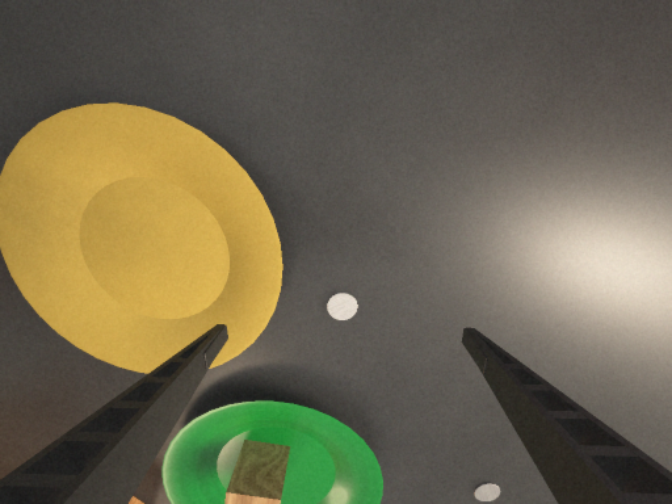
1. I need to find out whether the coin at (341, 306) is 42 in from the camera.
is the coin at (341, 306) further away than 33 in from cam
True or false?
false
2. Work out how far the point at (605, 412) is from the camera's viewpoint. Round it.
The depth is 9 in.
